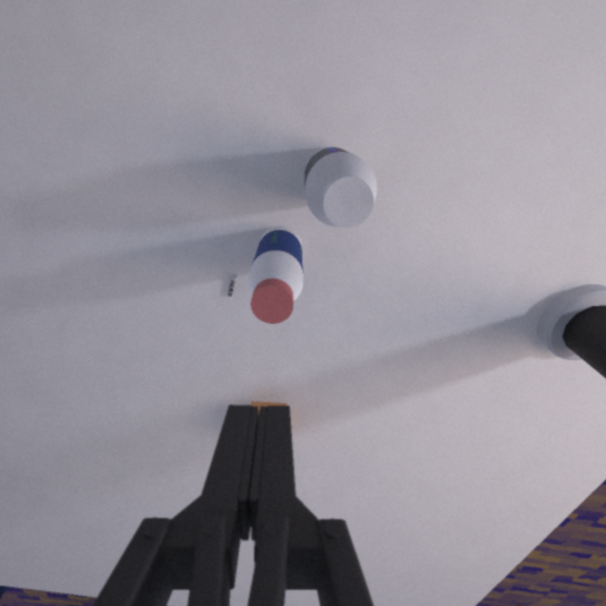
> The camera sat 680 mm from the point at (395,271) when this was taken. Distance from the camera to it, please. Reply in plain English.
The z-distance from the camera to the point at (395,271) is 680 mm.
